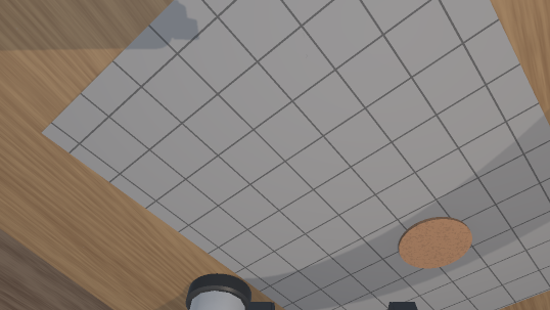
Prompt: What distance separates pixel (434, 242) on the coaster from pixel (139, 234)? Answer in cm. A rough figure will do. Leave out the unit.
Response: 37

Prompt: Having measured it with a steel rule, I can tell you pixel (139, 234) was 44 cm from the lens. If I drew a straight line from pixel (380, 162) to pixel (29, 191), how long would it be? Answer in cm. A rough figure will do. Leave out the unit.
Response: 38

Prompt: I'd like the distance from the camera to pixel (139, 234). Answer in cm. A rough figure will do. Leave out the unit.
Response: 44

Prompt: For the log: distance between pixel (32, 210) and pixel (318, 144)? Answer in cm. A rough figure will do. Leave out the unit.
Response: 33

